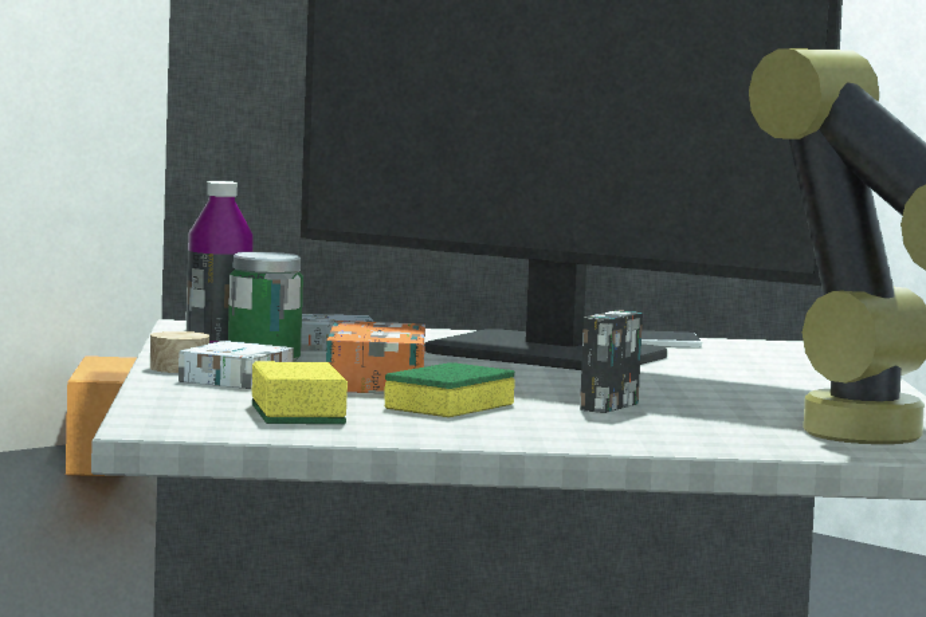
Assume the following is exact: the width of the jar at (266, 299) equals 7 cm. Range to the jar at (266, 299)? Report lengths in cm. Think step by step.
Actual size = 7.0 cm (from the question)
Endpoints: (230, 305), (301, 307)
Apparent size = √((301 − 230)² + (307 − 305)²) = 71 px
Focal length ≈ 2770 px
Depth = focal length × actual size ÷ apparent size = 2770 × 7.0 ÷ 71 = 273.1 cm
